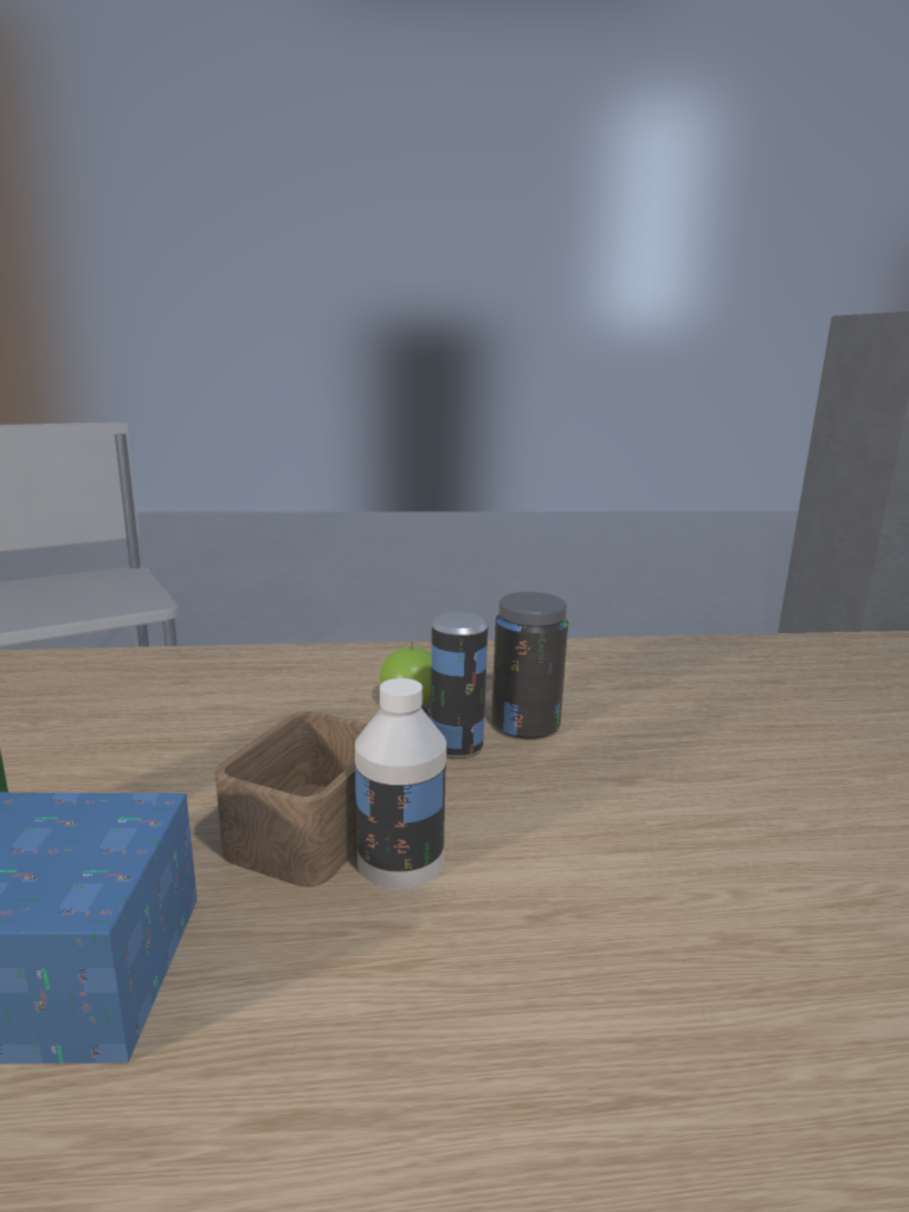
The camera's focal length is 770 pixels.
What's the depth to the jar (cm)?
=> 74.9 cm
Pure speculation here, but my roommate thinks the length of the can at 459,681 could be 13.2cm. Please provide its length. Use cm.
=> 14 cm
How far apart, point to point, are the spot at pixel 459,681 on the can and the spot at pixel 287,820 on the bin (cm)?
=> 22.2 cm
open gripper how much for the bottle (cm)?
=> 6.3 cm
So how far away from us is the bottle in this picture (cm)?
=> 53.5 cm
